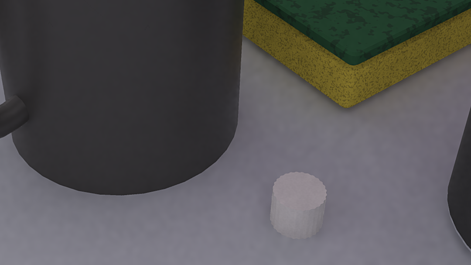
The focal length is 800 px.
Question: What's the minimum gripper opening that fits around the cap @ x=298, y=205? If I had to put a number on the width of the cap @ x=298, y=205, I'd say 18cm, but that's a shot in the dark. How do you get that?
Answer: Distance: about 25.7 cm
Opposite edges: (271, 202), (324, 208)
Size in pixels = sqrt((324 - 271)^2 + (208 - 202)^2) = 53 px
Physical size = distance * size in pixels / focal length = 25.7 * 53 / 800 = 1.7 cm
